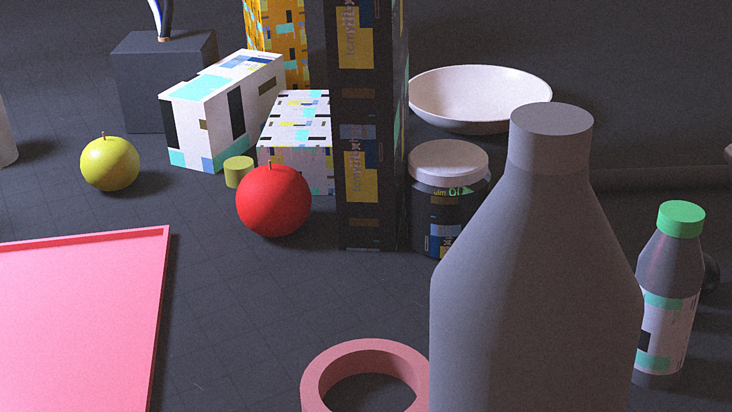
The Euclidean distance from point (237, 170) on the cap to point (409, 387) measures 37.4 cm.
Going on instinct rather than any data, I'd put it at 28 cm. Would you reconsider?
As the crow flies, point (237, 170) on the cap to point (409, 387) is 37.4 cm.
